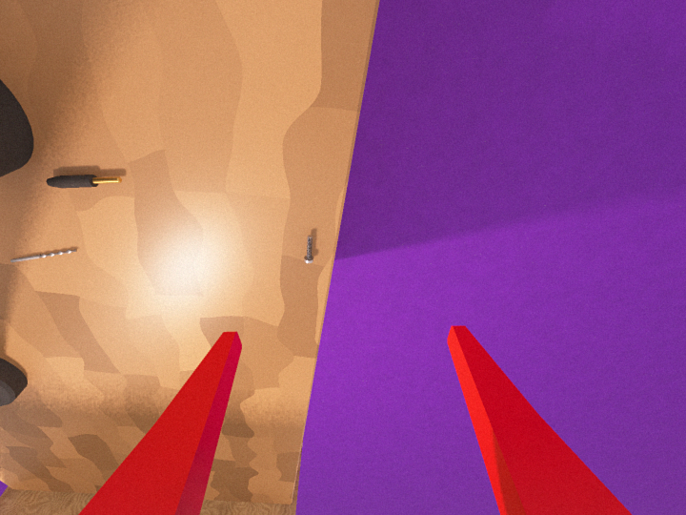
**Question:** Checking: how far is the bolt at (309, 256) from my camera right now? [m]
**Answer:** 0.243 metres

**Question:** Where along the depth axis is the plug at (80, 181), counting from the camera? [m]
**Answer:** 0.204 metres

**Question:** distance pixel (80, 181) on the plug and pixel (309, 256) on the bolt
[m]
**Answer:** 0.158 metres

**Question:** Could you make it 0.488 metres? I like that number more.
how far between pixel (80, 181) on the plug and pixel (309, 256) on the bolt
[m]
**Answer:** 0.158 metres

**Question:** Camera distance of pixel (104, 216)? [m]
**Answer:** 0.229 metres

